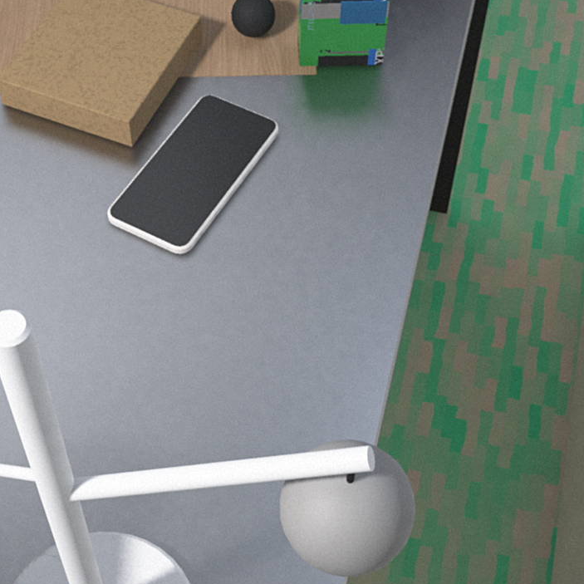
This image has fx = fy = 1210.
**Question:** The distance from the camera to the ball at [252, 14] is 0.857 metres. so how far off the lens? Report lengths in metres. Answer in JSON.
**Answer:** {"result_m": 0.857}

